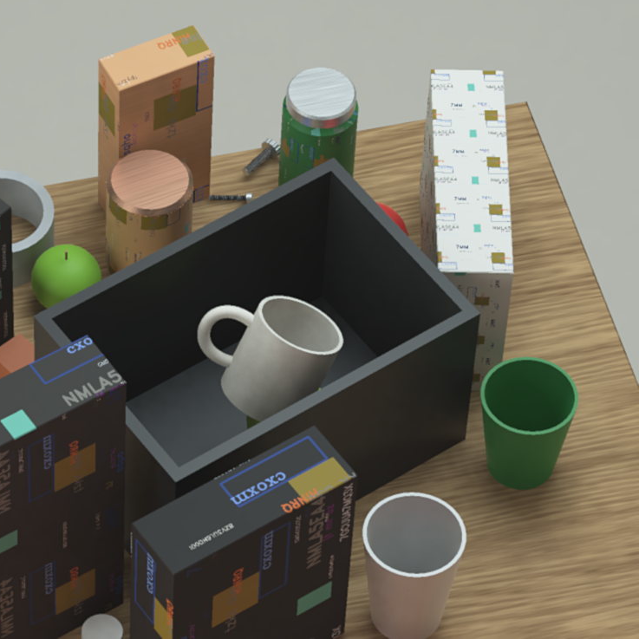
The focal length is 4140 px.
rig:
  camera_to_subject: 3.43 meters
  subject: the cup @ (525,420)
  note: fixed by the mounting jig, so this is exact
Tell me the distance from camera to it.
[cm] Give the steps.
Distance ~ 343.0 cm (your figure)
No estimate is needed, so the answer is 343.0 cm.
